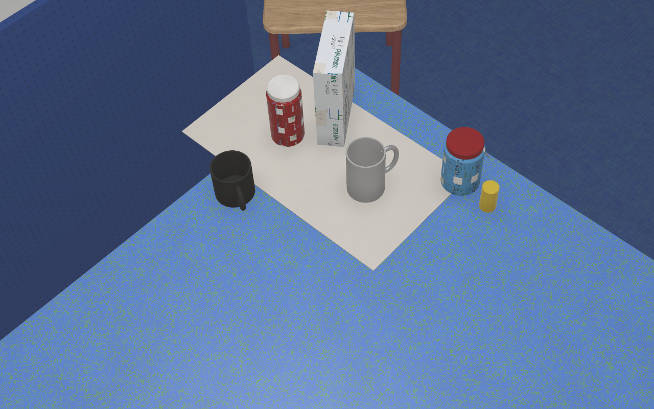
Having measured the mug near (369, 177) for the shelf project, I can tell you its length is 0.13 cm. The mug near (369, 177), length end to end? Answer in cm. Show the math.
0.13 cm can't be right, so I'll go by the picture.
Distance from the camera ≈ 181.6 cm
Opposite edges: (355, 200), (377, 139)
Size in the image = √((377 − 355)² + (200 − 139)²) = 65 px
Focal length ≈ 940 px
True size = distance from the camera × size in the image ÷ focal length = 181.6 × 65 ÷ 940 = 12.6 cm
